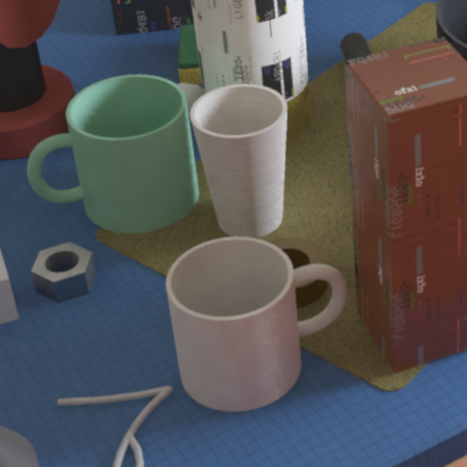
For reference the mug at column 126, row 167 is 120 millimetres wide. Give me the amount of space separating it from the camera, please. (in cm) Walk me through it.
Real size = 12.0 cm (your figure)
Endpoints: (26, 168), (191, 146)
Size in the image = sqrt((191 - 26)**2 + (168 - 146)**2) = 166 px
Focal length ~ 1310 px
Depth = focal length * real size / size in the image = 1310 * 12.0 / 166 = 94.7 cm
